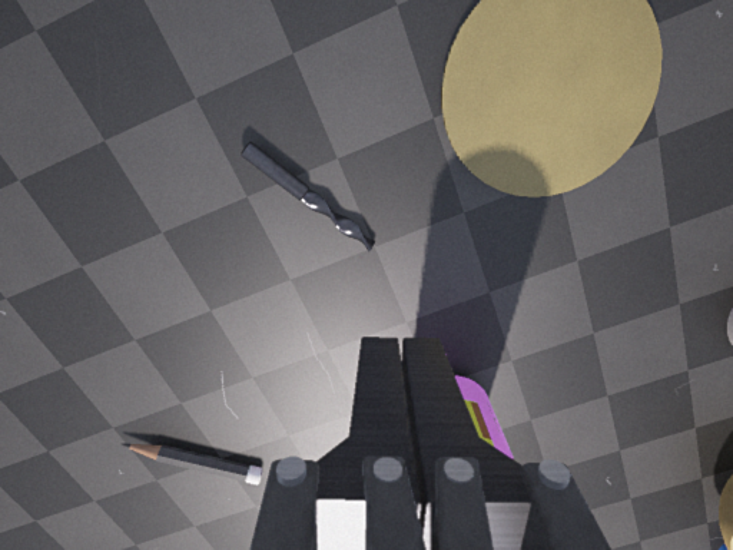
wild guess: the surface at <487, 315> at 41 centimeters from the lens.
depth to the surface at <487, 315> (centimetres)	26
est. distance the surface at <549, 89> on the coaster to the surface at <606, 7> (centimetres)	4
